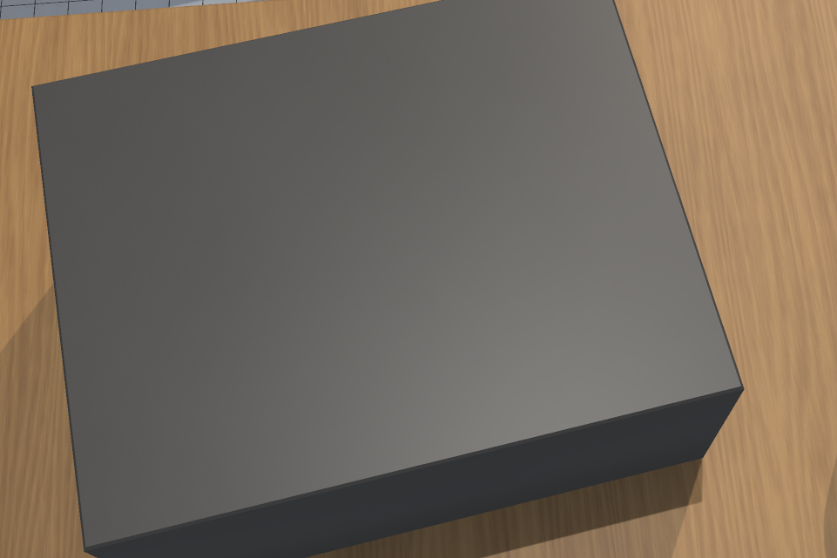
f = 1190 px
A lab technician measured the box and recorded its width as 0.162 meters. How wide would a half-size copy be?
0.081 meters.
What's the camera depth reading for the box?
0.303 meters.
